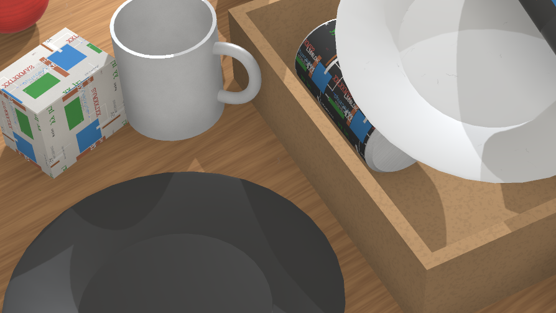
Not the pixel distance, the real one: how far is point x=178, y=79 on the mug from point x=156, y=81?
0.7 inches.
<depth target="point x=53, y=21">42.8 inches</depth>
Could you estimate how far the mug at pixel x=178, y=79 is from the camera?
36.7 inches.
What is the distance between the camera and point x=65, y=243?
35.2 inches.
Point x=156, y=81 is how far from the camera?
36.7 inches.
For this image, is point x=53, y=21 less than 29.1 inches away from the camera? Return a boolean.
False
